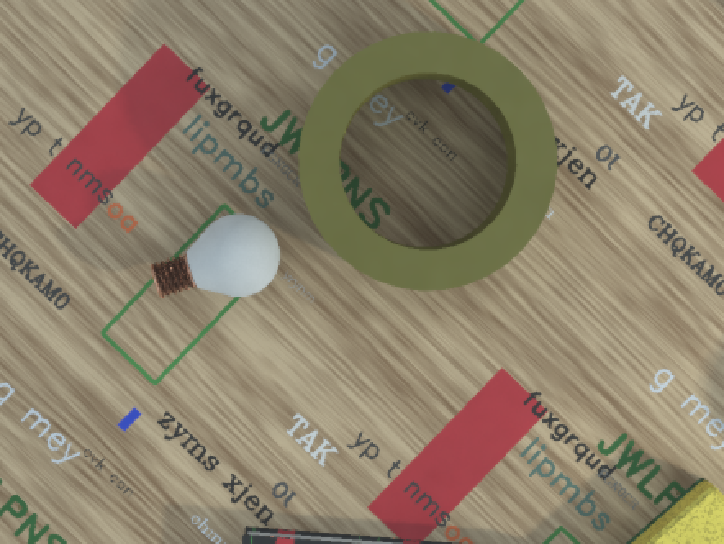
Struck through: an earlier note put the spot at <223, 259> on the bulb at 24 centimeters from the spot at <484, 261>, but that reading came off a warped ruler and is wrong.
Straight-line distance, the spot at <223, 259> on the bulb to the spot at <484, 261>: 11.3 centimeters.
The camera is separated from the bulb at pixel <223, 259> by 85.7 centimeters.
